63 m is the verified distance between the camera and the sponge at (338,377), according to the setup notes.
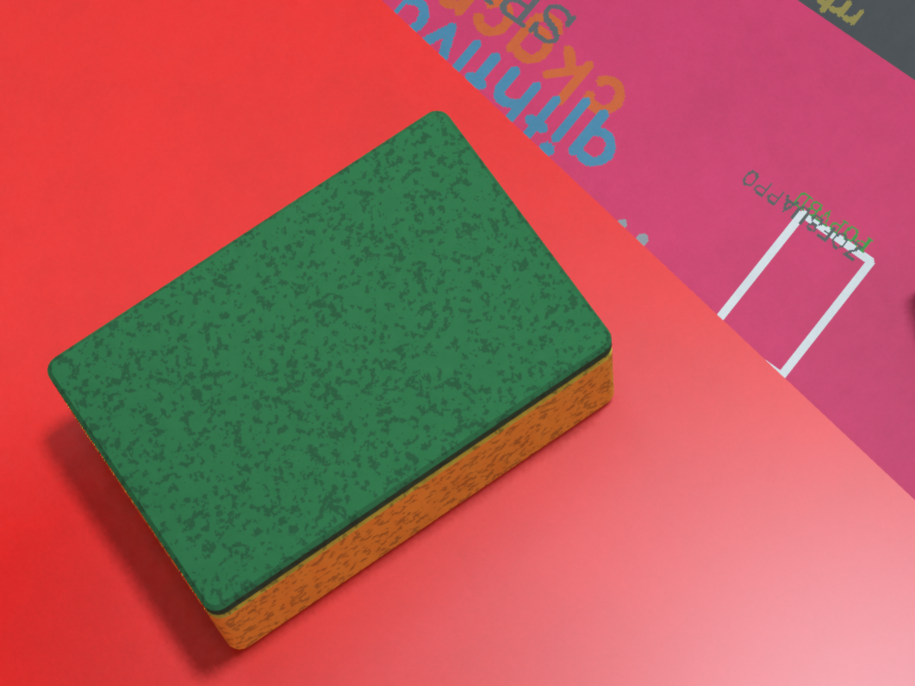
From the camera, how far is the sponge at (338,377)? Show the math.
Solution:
63 m can't be right, so I'll go by the picture.
Real span ≈ 10.4 cm
Edge pixels: (138, 511), (539, 239)
Span in the image = sqrt((539 - 138)^2 + (511 - 239)^2) = 485 px
Focal length ≈ 2960 px
Distance = focal length * real span / span in the image = 2960 * 10.4 / 485 = 63.5 cm
